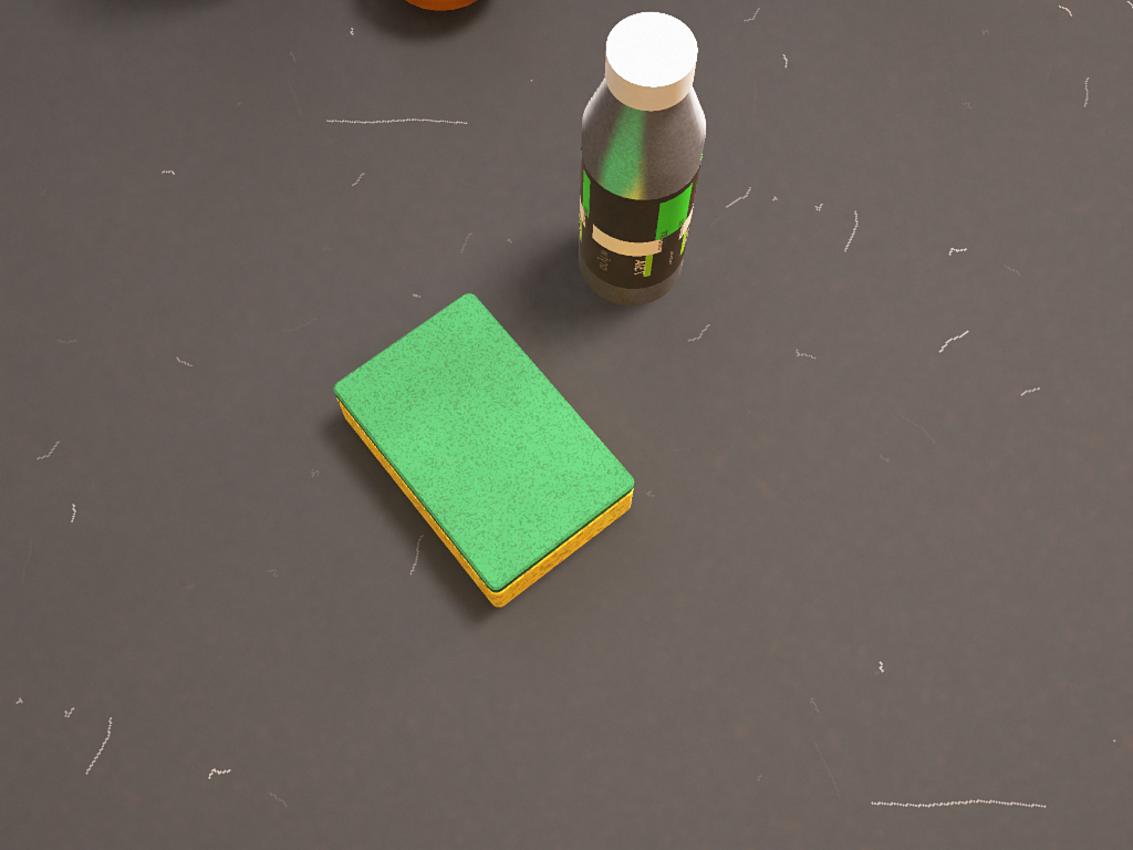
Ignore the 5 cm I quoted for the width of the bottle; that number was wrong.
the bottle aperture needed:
4 cm.
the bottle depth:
44 cm.
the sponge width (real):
7 cm.
